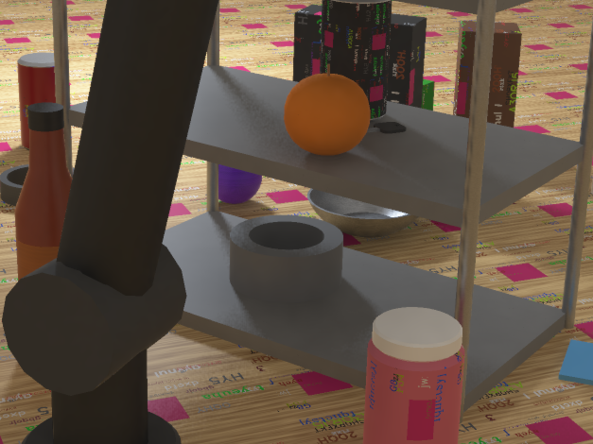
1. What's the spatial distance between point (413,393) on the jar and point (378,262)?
40.5cm.
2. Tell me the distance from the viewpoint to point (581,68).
222.6cm.
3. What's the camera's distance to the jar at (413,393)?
95.6cm.
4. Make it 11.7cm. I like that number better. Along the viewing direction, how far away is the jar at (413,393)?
95.6cm.
